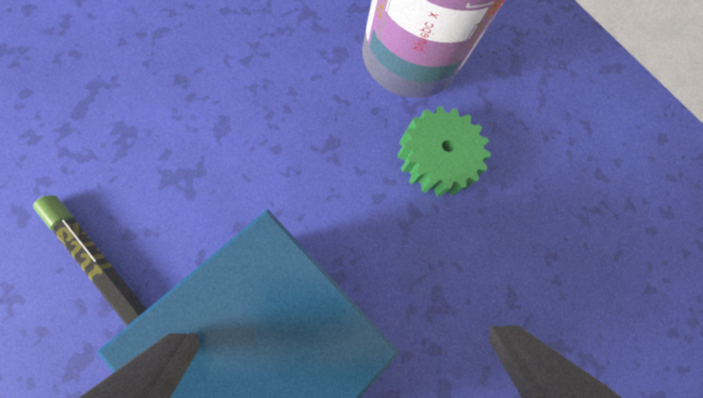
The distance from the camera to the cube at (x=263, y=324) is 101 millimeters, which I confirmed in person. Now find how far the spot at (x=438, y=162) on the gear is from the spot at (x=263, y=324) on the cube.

approximately 113 millimeters

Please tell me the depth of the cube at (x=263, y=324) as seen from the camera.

101 millimeters

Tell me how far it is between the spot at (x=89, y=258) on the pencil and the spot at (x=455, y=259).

approximately 163 millimeters

